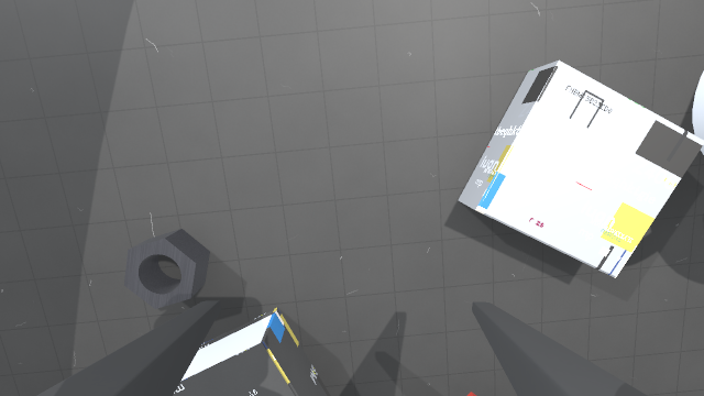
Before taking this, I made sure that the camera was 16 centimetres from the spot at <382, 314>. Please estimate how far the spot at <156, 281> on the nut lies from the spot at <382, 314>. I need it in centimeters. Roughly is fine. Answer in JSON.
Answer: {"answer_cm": 10}
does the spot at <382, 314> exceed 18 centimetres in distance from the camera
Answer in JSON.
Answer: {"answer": false}
